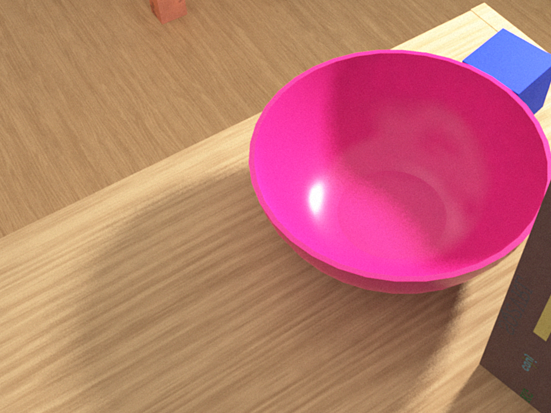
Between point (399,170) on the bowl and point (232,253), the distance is 117 millimeters.
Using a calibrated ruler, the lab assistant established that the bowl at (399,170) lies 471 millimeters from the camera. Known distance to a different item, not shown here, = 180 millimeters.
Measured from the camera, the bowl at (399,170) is 471 millimeters away.
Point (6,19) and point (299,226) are 2480 millimeters apart.
